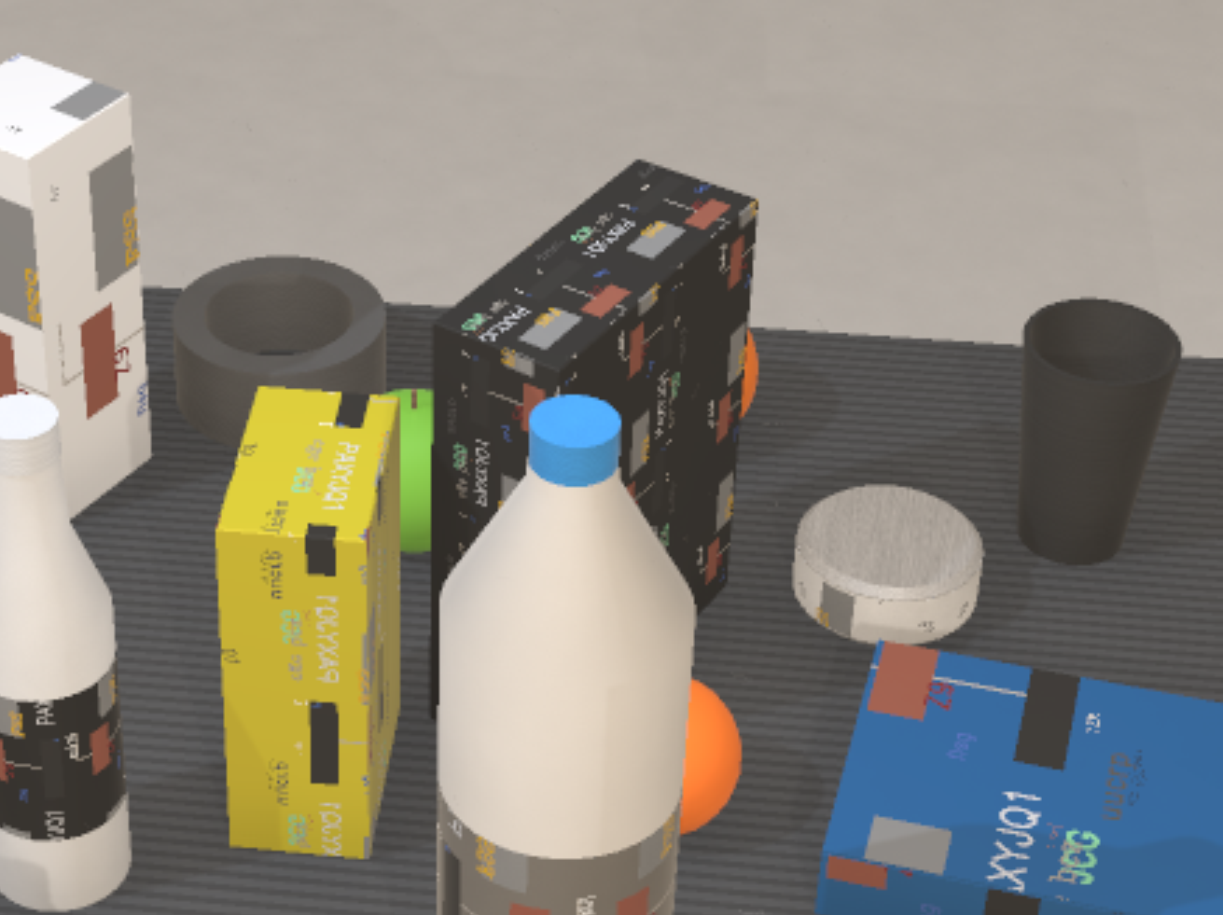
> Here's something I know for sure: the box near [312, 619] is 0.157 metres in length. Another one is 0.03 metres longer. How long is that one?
0.187 metres
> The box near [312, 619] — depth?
approximately 0.949 metres
